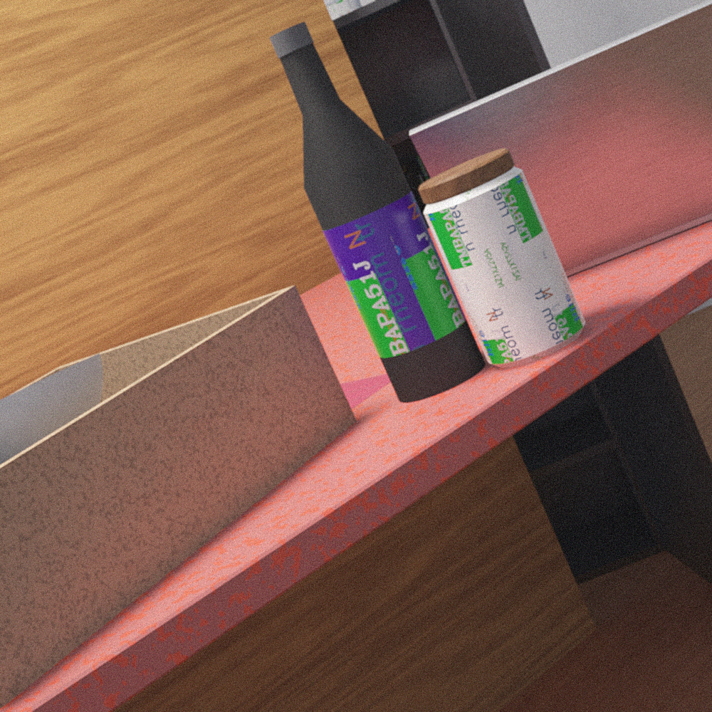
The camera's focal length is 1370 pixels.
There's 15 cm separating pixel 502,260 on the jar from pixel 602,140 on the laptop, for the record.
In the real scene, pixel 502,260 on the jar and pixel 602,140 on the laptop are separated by 15 cm, point to point.
